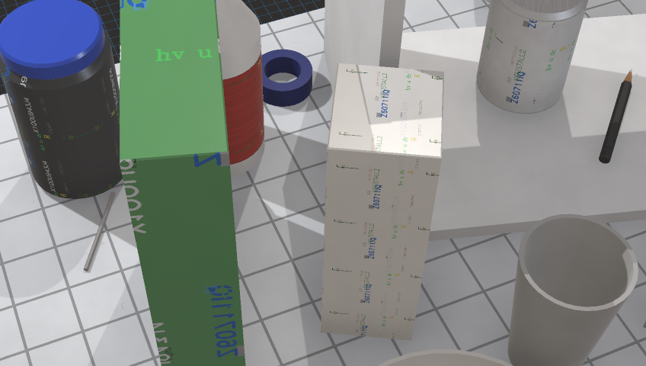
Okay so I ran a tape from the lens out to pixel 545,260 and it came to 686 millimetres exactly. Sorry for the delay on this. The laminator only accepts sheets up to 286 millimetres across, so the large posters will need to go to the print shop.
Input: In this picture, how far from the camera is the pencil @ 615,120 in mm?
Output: about 843 millimetres
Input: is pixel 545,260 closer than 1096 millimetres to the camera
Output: yes
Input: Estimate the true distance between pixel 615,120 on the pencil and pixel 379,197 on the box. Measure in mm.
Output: about 320 millimetres
